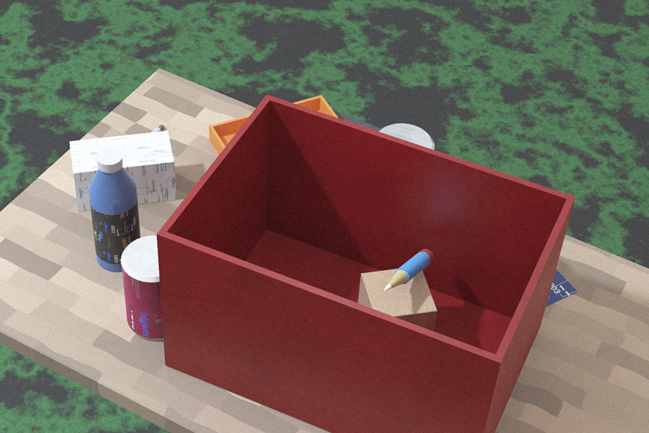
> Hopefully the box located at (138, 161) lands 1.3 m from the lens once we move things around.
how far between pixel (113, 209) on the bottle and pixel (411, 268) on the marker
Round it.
~0.4 m
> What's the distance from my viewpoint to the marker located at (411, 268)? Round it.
~1.4 m
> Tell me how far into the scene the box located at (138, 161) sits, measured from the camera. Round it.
~1.6 m
